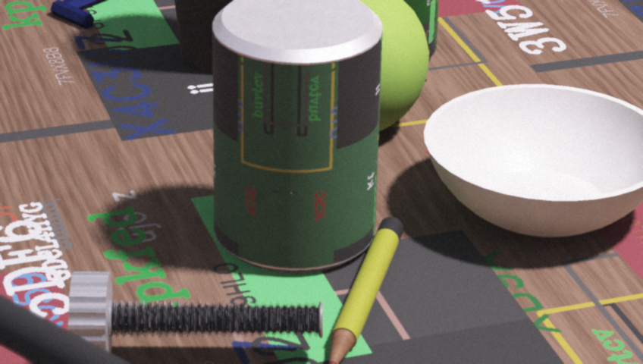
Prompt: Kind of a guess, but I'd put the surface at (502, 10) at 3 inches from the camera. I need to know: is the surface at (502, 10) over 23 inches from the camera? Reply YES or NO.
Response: YES.

